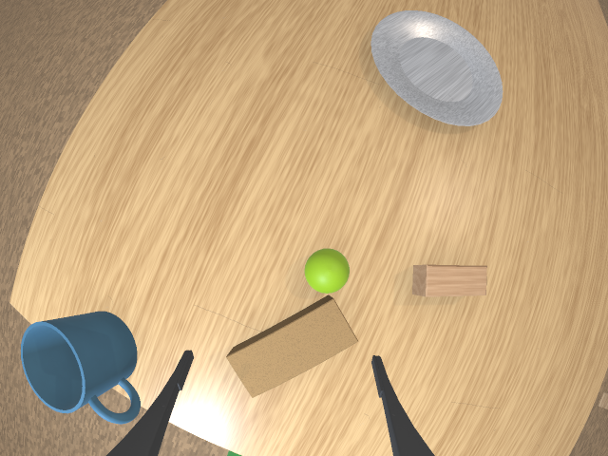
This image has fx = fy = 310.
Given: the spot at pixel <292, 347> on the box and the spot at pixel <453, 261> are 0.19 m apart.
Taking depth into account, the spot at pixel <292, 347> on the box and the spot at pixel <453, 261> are 0.19 m apart.
